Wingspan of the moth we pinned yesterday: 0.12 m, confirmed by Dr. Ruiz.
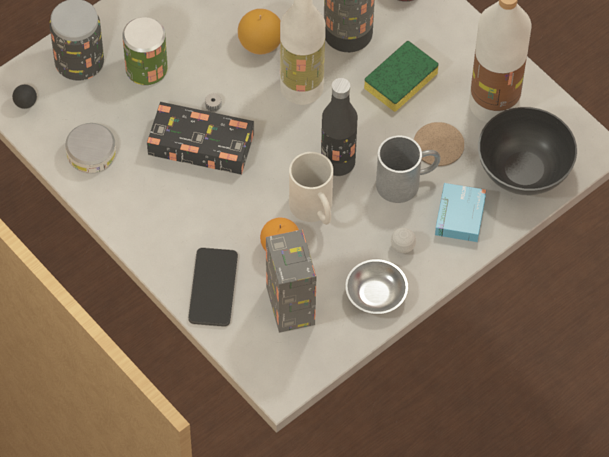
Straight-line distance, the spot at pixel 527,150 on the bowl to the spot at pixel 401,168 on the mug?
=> The segment joining the spot at pixel 527,150 on the bowl and the spot at pixel 401,168 on the mug has a length of 0.22 m.
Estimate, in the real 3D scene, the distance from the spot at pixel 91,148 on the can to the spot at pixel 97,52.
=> The segment joining the spot at pixel 91,148 on the can and the spot at pixel 97,52 has a length of 0.18 m.
